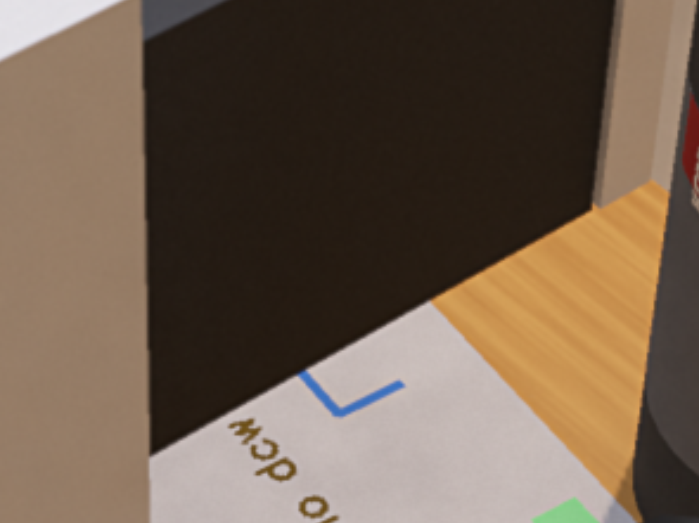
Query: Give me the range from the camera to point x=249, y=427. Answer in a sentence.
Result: Point x=249, y=427 sits 99.9 cm from the camera.
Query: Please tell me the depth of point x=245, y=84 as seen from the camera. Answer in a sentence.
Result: The distance between the lens and point x=245, y=84 is 55.8 cm.
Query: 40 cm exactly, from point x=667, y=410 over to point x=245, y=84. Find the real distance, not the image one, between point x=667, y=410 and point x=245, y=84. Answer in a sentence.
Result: Going straight from point x=667, y=410 to point x=245, y=84 covers 40 cm.
